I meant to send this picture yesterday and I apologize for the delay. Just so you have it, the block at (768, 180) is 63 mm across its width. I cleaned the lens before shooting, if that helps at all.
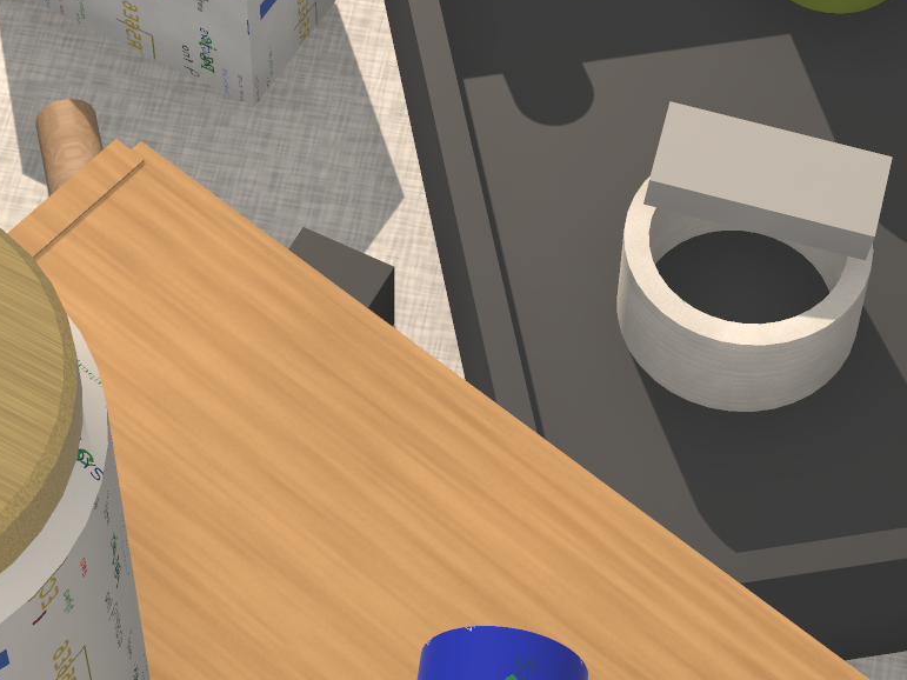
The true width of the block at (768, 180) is 63 mm.
